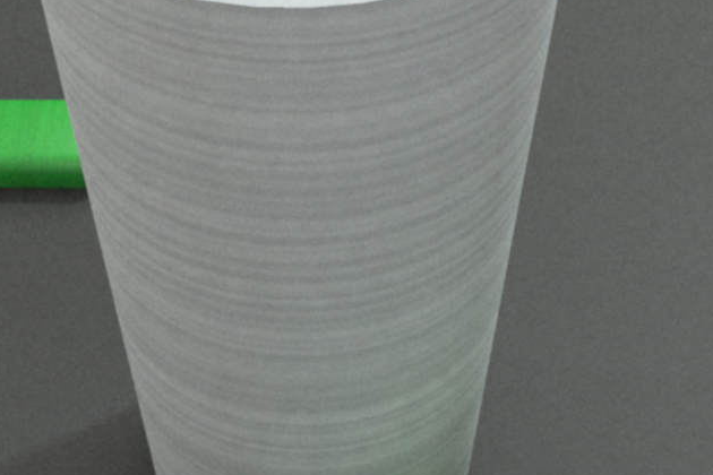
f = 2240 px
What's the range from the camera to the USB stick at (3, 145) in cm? The camera is 38.2 centimetres from the USB stick at (3, 145).
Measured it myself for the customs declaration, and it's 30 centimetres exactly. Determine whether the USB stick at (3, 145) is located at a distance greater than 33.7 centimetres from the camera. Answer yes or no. No
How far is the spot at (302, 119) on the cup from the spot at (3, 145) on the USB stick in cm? I get 11.1 centimetres.
